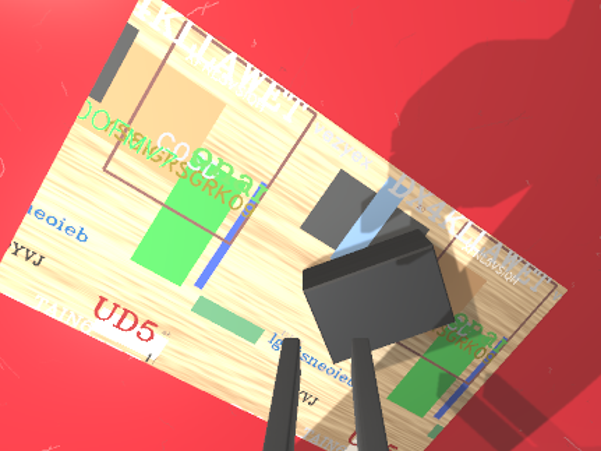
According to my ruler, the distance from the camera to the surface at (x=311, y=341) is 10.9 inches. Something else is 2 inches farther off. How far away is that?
12.9 inches.

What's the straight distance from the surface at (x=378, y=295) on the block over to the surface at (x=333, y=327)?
Approximately 1.4 inches.

